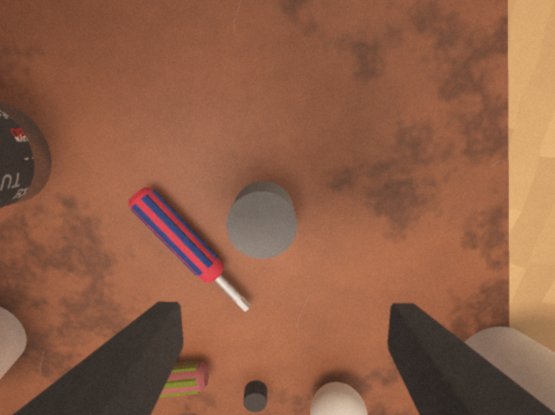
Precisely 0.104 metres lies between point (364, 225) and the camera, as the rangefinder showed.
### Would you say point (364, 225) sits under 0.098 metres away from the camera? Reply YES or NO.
NO

